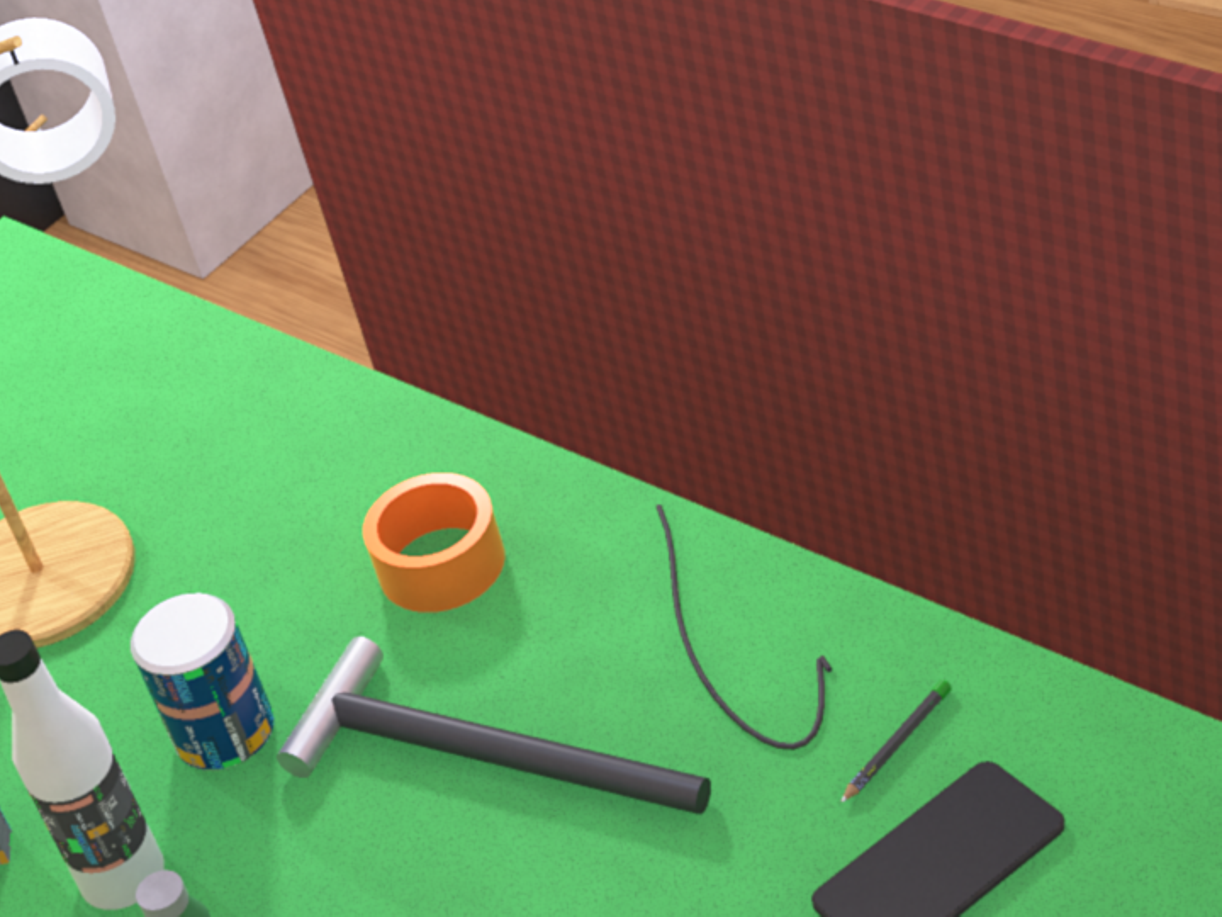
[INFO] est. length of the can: 0.13 m
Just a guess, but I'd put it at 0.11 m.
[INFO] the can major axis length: 0.13 m
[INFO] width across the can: 0.07 m
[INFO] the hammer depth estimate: 1.8 m
